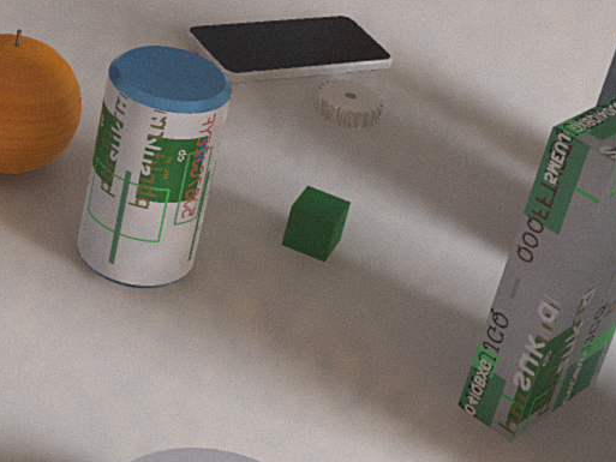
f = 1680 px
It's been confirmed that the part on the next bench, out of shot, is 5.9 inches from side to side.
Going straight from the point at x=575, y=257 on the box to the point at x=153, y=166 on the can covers 9 inches.
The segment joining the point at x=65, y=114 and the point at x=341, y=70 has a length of 11.1 inches.
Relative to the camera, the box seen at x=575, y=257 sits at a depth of 32.8 inches.
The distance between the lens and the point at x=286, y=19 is 48.8 inches.
